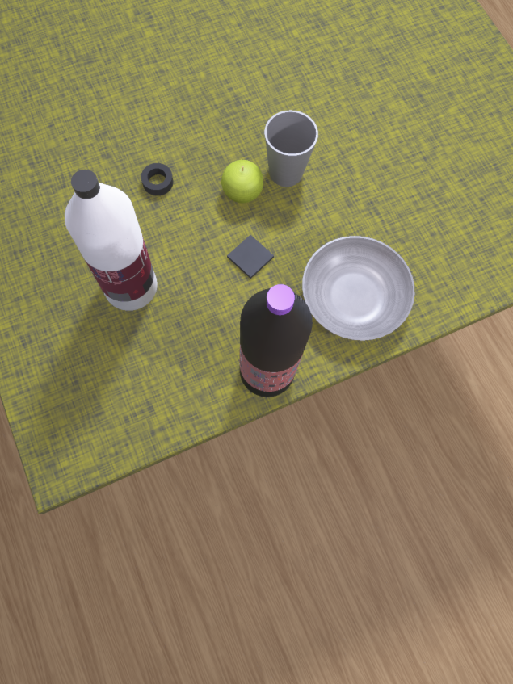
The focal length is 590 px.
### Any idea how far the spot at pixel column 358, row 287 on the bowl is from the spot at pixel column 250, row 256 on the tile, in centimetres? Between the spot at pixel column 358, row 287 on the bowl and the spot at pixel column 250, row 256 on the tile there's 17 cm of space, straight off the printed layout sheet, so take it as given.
17 cm

